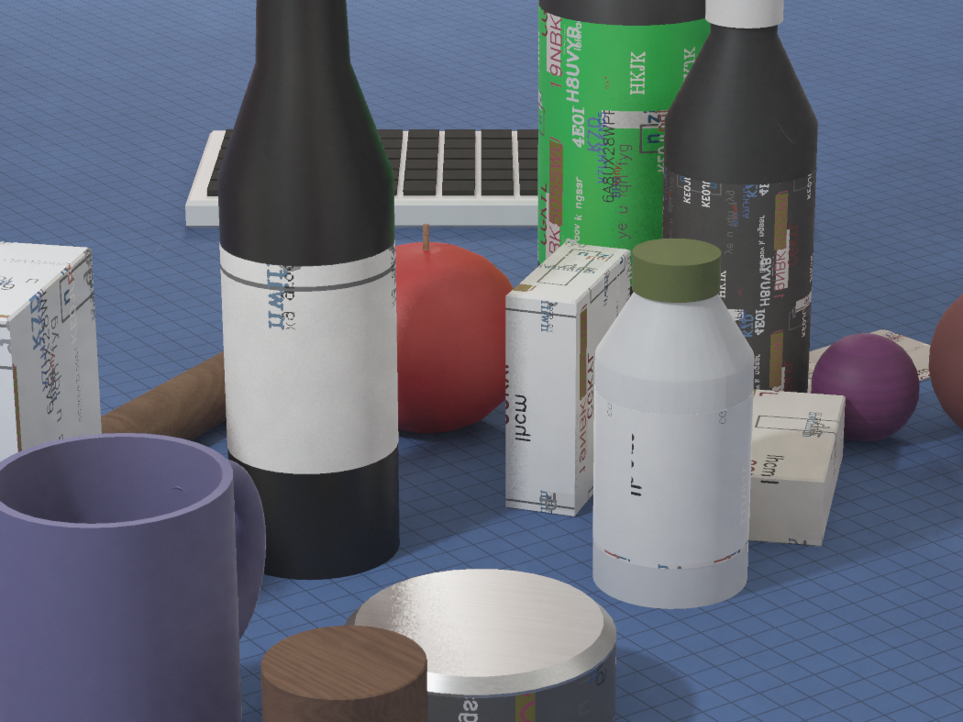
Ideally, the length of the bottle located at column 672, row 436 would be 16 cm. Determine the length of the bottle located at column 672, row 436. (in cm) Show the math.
Depth: about 94.5 cm
Edge pixels: (668, 608), (677, 239)
Size in pixels = sqrt((677 - 668)^2 + (608 - 239)^2) = 369 px
Focal length: about 2780 px
True size = depth * size in pixels / focal length = 94.5 * 369 / 2780 = 12.5 cm
